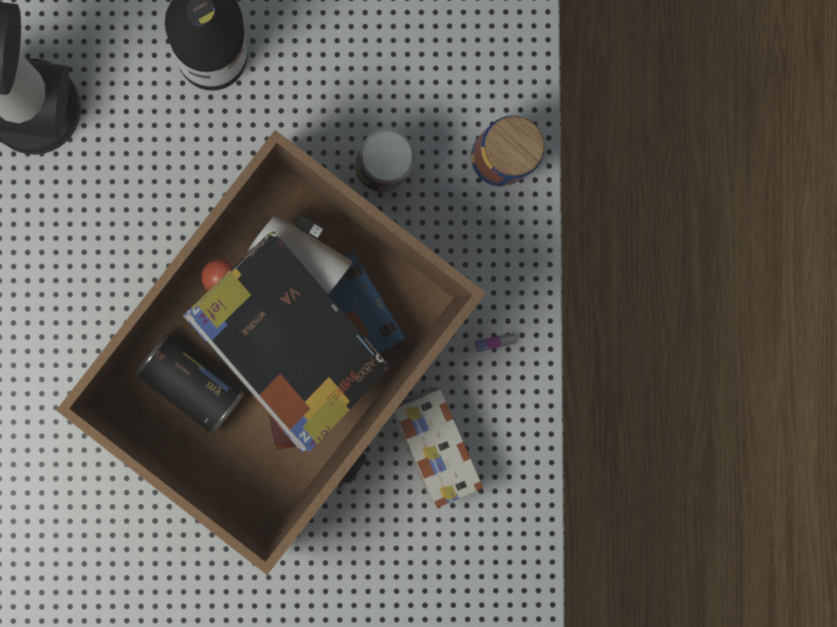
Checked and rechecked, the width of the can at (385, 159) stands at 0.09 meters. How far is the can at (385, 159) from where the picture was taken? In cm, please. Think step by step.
Actual size = 9.0 cm (from the question)
Edges: (360, 148), (409, 172)
Apparent size = sqrt((409 - 360)^2 + (172 - 148)^2) = 55 px
Focal length ≈ 1700 px
Depth = focal length * actual size / apparent size = 1700 * 9.0 / 55 = 278.2 cm
